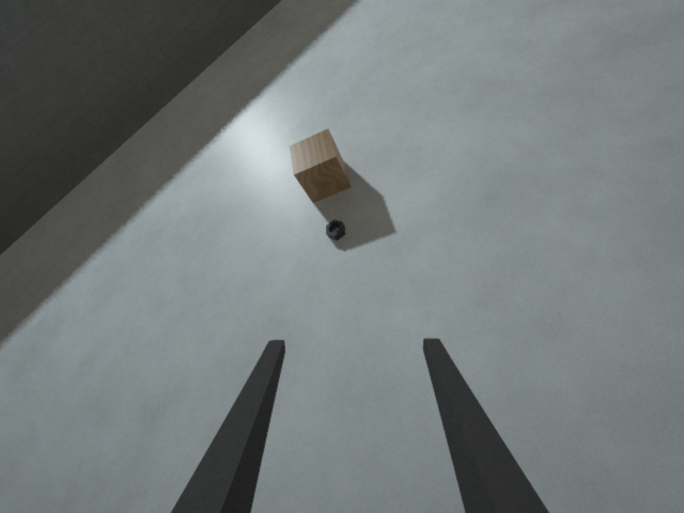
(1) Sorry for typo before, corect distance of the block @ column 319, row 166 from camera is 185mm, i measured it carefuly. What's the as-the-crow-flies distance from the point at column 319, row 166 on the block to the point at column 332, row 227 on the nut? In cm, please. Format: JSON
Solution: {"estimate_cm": 3.7}
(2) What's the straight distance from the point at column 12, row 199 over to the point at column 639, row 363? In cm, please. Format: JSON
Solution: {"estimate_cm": 59.2}
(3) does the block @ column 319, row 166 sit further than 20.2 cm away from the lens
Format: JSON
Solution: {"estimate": false}
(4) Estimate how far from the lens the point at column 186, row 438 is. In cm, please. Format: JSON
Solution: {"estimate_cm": 16}
